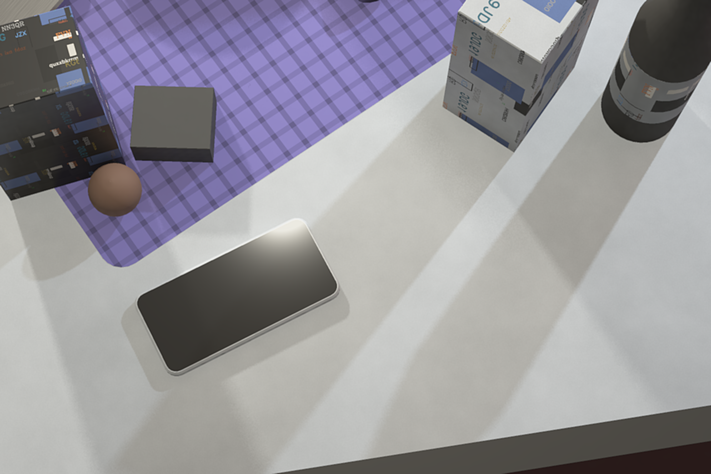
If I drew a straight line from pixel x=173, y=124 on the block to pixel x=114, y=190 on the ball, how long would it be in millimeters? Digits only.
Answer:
69
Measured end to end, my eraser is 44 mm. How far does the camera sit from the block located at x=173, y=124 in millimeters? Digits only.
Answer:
1090
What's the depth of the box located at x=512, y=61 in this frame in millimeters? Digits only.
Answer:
983
